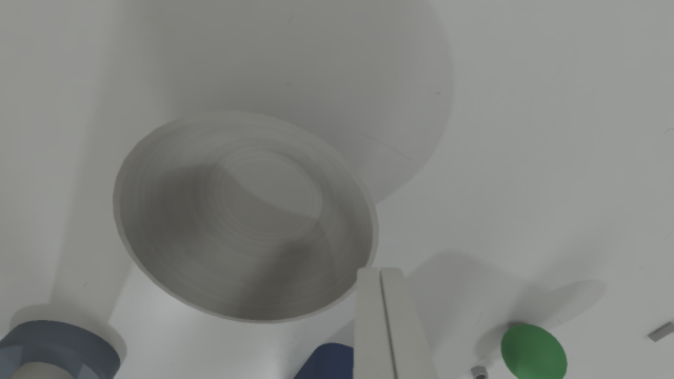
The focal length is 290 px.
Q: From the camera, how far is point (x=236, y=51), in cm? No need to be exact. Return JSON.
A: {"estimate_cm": 14}
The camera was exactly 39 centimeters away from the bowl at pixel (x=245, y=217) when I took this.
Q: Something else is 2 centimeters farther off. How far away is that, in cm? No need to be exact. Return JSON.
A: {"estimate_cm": 41}
